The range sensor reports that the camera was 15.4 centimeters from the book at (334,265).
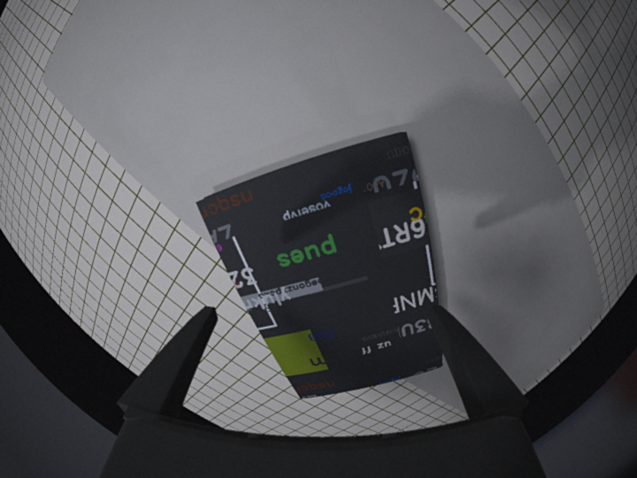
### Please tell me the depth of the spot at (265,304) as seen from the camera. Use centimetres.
The range from the camera to the spot at (265,304) is 16.6 centimeters.

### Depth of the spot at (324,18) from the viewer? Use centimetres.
The distance between the lens and the spot at (324,18) is 11.4 centimeters.

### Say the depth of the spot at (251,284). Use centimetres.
The camera sees the spot at (251,284) at a depth of 16.1 centimeters.

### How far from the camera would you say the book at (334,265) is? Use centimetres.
The depth of the book at (334,265) is 15.4 centimeters.

